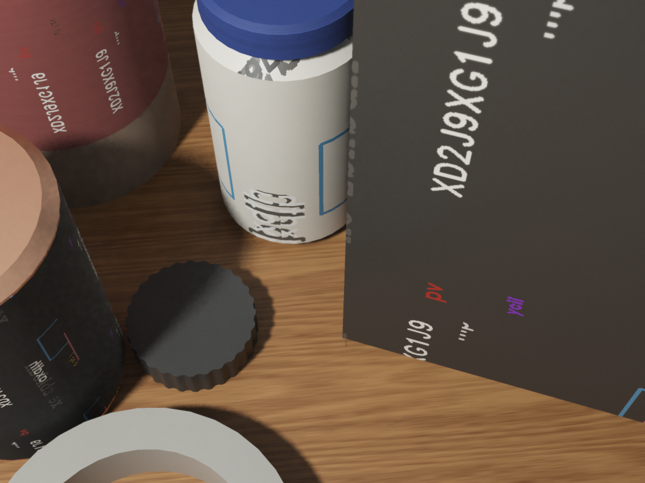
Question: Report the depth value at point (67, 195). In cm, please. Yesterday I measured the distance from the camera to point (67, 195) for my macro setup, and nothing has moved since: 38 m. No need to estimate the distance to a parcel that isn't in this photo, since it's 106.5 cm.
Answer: It looks closer to 38.4 cm, so I'd double-check that 38 m.

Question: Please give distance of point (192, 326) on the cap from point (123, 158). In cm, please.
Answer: About 7.9 cm

